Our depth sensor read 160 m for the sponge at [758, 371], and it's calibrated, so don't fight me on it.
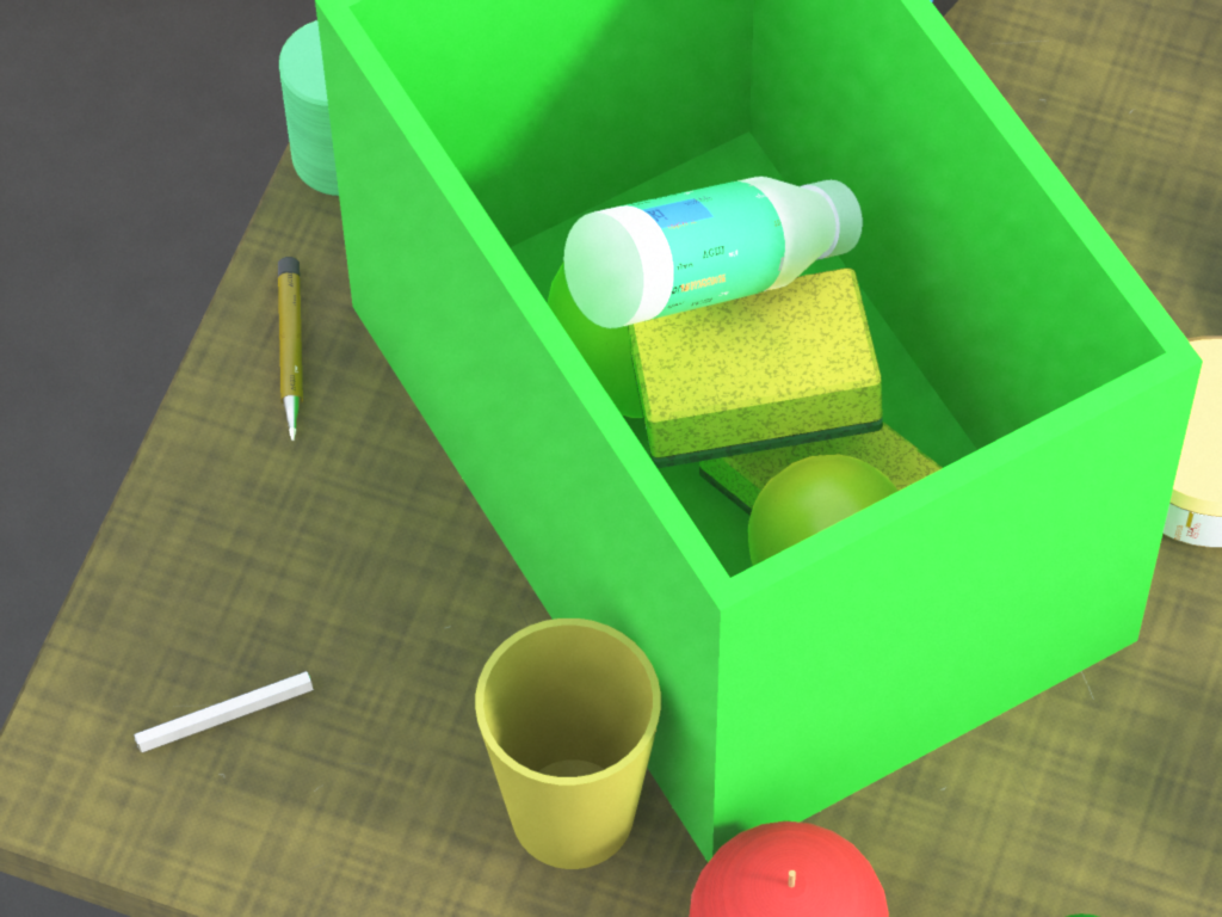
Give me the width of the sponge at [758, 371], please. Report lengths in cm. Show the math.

160 m can't be right, so I'll go by the picture.
Distance ≈ 156.5 cm
Opposite edges: (743, 297), (770, 449)
Size in pixels = √((770 − 743)² + (449 − 297)²) = 154 px
Focal length ≈ 3980 px
Actual size = distance × size in pixels / focal length = 156.5 × 154 / 3980 = 6.1 cm
